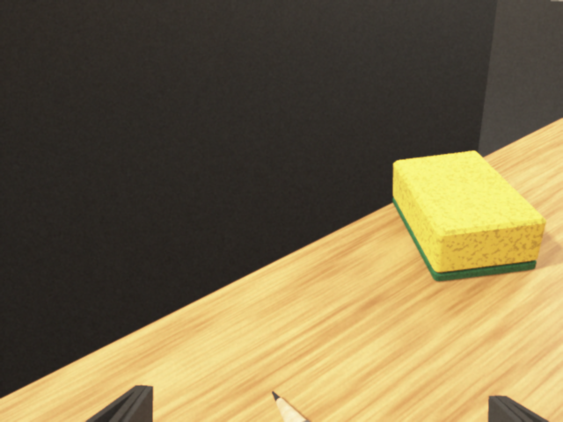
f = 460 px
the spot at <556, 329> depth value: 22.5 cm
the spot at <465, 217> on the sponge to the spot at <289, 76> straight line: 46.4 cm
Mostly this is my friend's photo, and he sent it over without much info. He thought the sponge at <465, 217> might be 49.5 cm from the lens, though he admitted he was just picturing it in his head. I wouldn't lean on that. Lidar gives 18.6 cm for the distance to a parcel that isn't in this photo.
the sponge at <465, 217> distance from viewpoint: 25.3 cm
